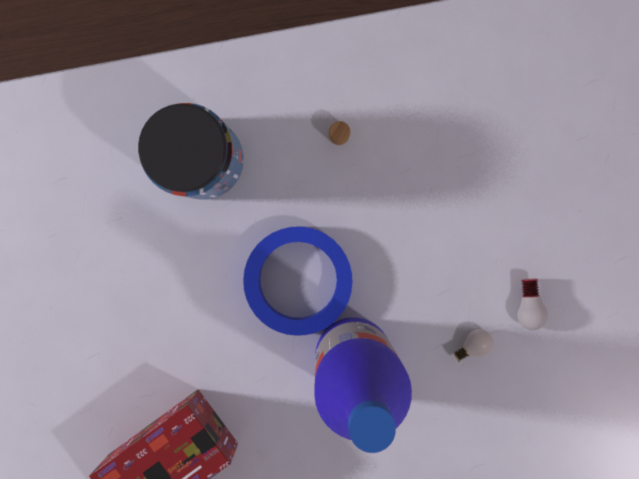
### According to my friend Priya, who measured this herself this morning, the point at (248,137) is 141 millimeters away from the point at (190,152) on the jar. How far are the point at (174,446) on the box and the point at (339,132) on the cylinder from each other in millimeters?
329

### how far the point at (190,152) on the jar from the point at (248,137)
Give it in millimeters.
141

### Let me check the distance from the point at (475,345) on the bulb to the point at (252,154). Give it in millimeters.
286

